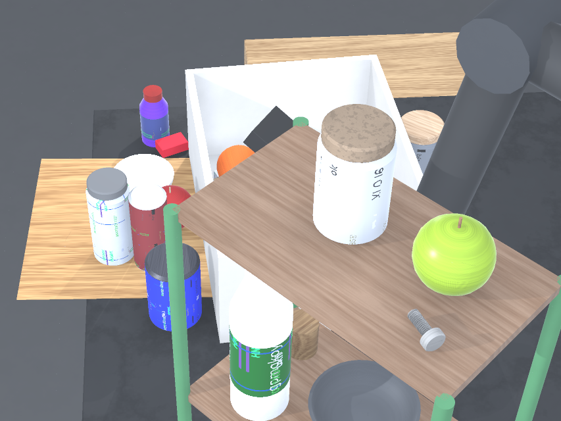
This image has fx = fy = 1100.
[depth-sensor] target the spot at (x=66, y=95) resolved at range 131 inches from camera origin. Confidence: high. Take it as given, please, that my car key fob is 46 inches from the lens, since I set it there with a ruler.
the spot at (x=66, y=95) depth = 131 inches.
